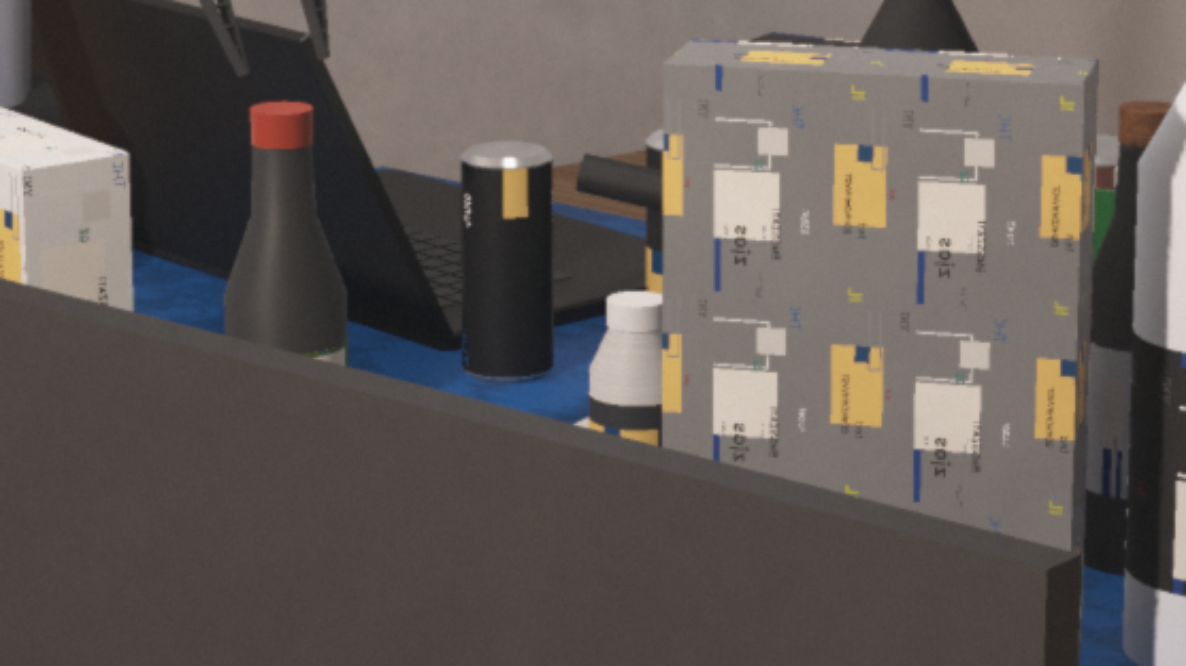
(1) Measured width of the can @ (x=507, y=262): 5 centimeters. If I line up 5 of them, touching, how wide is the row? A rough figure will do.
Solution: 25 centimeters
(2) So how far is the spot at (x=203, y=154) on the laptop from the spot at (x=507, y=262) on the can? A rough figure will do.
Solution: approx. 25 centimeters
